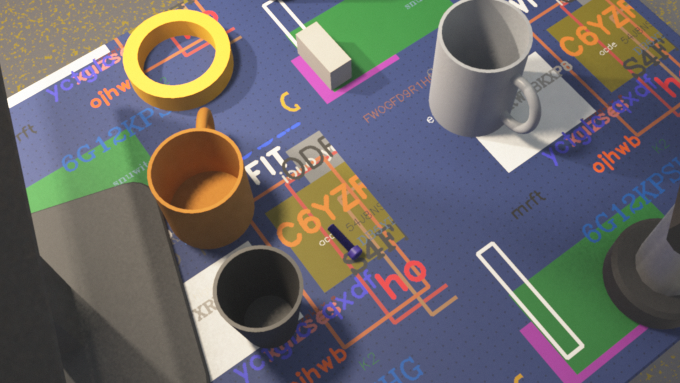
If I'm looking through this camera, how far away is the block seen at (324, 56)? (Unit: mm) 772
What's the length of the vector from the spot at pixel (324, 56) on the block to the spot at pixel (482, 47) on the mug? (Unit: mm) 150
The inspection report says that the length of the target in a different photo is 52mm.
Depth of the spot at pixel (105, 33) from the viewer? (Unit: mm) 1576
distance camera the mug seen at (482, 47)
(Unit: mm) 764
